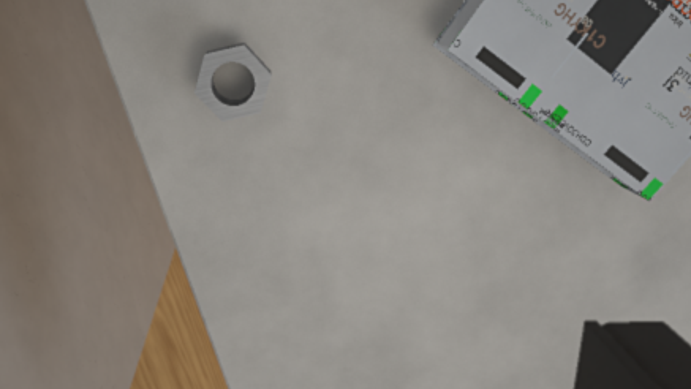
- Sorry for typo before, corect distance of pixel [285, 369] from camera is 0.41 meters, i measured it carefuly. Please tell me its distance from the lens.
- 0.41 meters
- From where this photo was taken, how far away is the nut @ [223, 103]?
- 0.324 meters
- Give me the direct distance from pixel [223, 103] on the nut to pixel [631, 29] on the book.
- 0.228 meters
